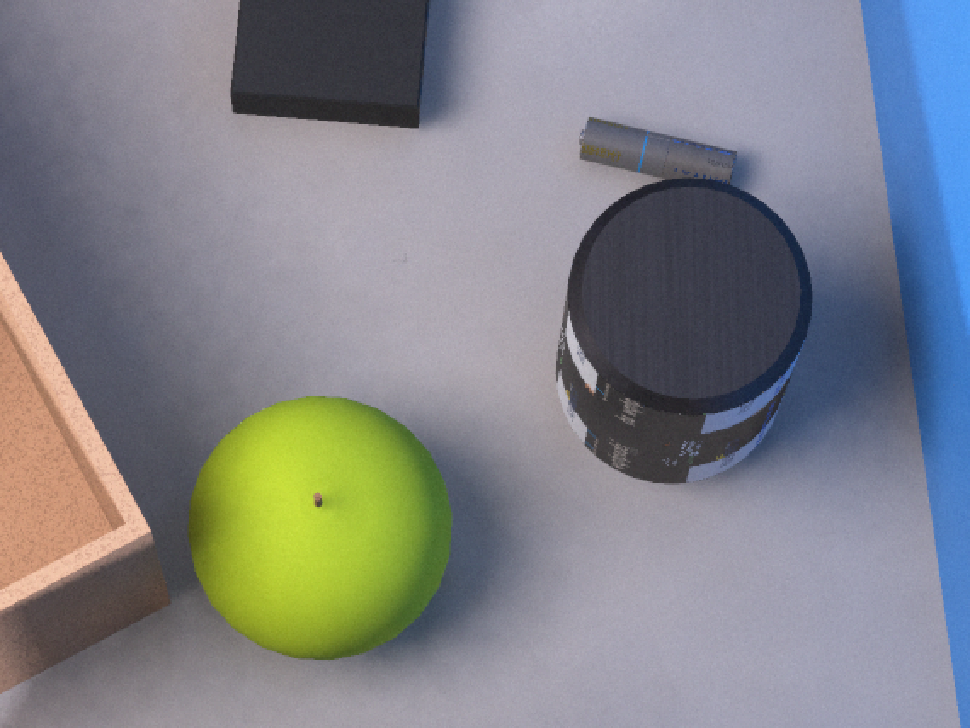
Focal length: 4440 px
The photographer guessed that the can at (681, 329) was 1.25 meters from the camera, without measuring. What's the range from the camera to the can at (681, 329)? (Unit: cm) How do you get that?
Real span ~ 7.2 cm
Endpoints: (566, 302), (797, 360)
Span in the image = sqrt((797 - 566)**2 + (360 - 302)**2) = 238 px
Depth = focal length * real span / span in the image = 4440 * 7.2 / 238 = 134.3 cm
